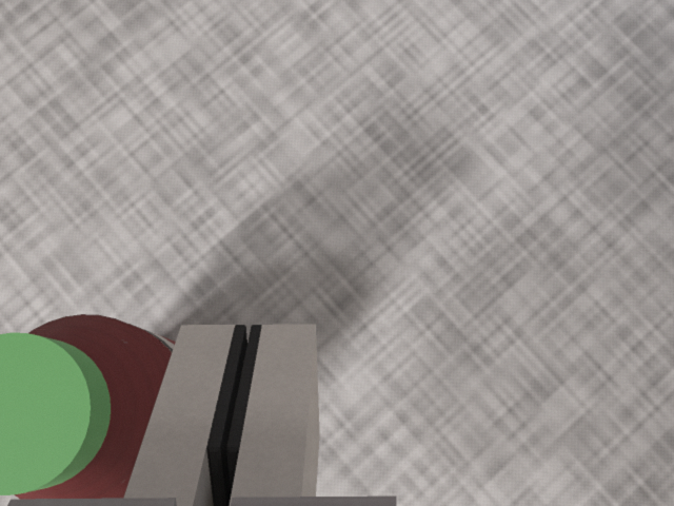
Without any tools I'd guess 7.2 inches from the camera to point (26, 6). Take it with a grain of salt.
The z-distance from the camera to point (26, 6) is 12.7 inches.
